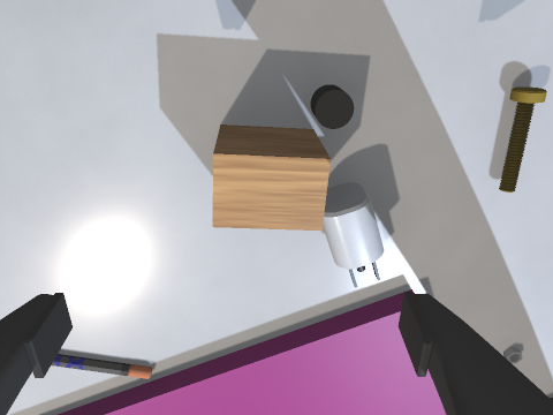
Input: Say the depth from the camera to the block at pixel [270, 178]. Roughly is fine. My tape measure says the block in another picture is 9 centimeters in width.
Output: Its depth is about 18 centimeters.
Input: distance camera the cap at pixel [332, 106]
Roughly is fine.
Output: I'd estimate 20 centimeters.
